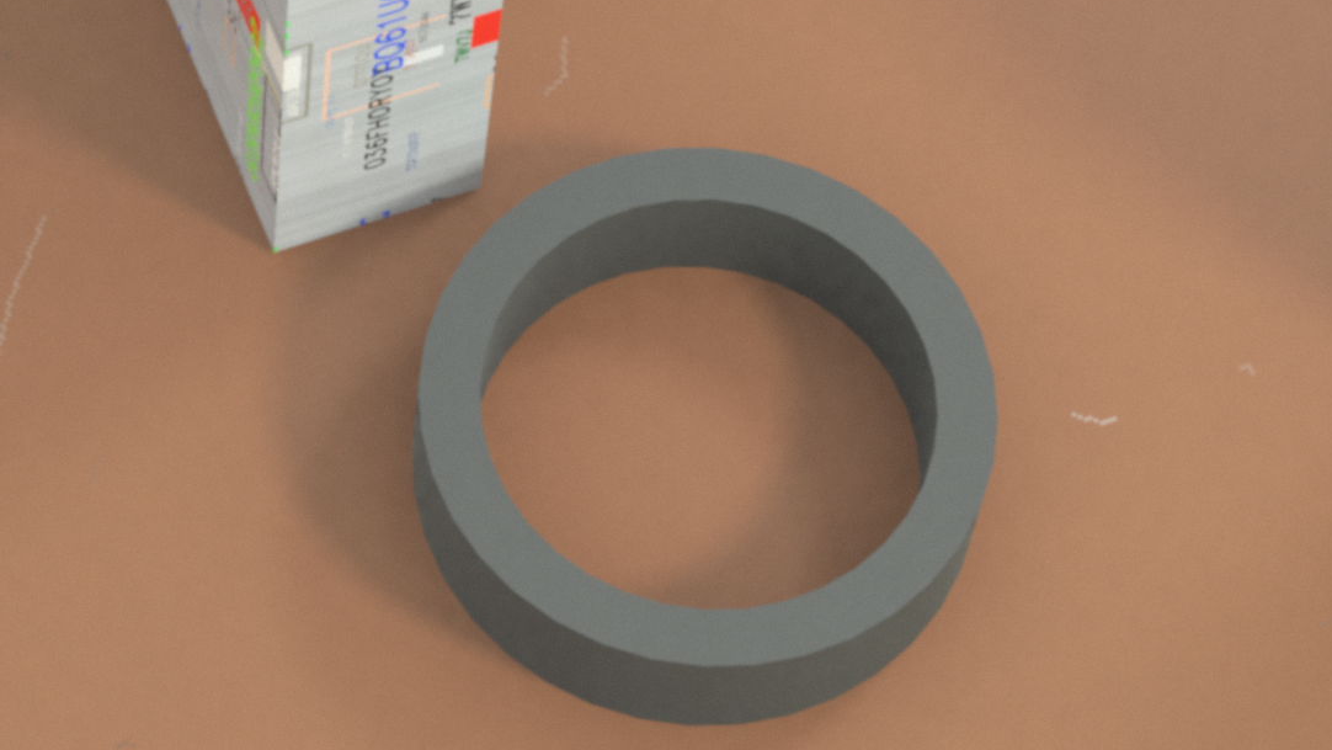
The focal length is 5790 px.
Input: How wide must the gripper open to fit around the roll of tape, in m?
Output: roughly 0.095 m
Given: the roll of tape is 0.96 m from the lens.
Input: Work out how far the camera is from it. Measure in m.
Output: 0.96 m
